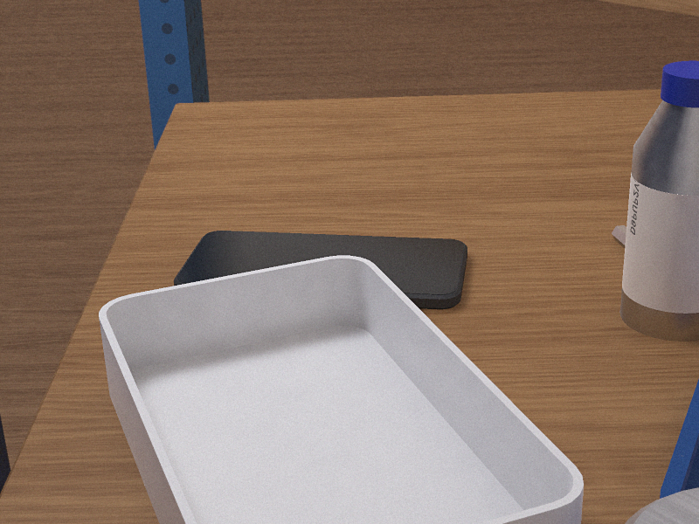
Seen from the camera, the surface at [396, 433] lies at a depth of 47 cm.
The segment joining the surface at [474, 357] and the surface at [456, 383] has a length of 7.2 cm.
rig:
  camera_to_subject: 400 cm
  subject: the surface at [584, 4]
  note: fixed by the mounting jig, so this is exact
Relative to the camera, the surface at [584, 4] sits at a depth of 400 cm.
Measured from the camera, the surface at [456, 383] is 45.9 cm away.
